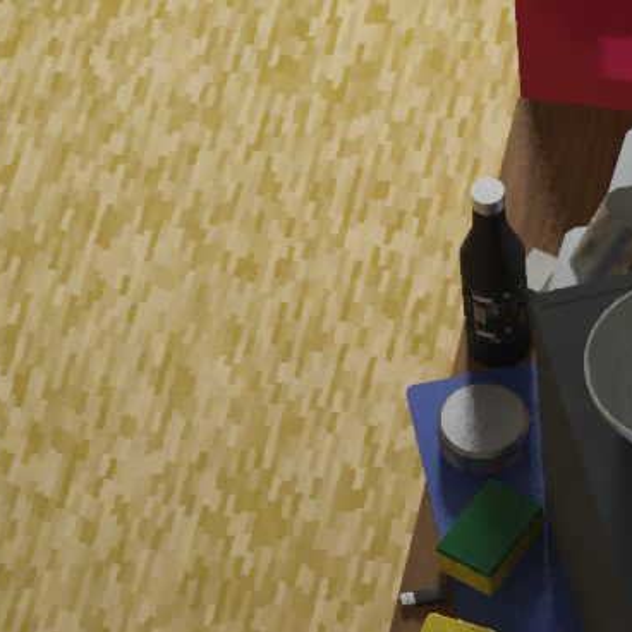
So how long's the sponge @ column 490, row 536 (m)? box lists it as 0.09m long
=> It's 0.09m long.
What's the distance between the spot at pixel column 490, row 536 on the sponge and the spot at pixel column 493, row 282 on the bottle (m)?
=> 0.22m
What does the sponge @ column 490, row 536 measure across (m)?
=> 0.06m
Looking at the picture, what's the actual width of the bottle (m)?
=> 0.06m wide.
